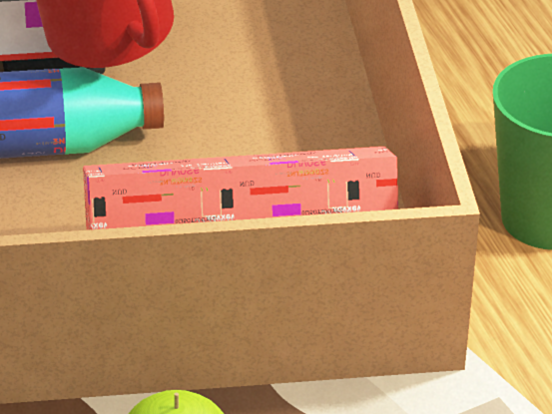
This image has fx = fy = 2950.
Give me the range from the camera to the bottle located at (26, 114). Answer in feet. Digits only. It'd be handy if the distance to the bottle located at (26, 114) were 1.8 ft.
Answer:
6.2
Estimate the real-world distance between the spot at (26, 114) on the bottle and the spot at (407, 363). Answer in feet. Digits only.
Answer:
1
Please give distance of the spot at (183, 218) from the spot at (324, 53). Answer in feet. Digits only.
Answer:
1
